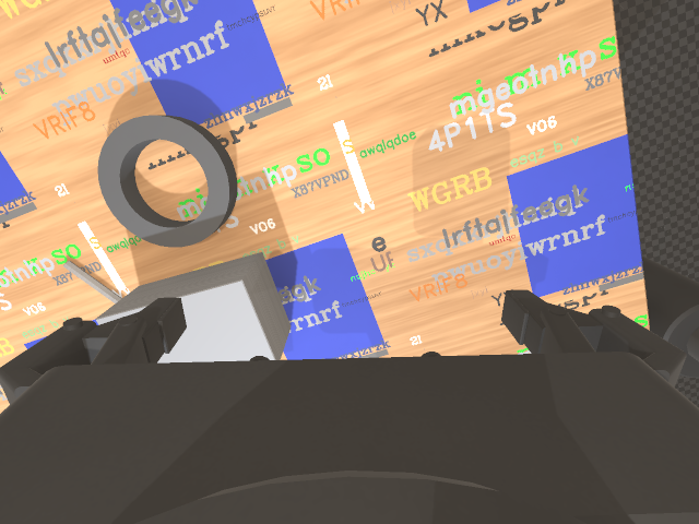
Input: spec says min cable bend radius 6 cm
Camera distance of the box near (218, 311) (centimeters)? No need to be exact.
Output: 32 cm.
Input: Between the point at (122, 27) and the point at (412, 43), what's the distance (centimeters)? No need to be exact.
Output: 24 cm.
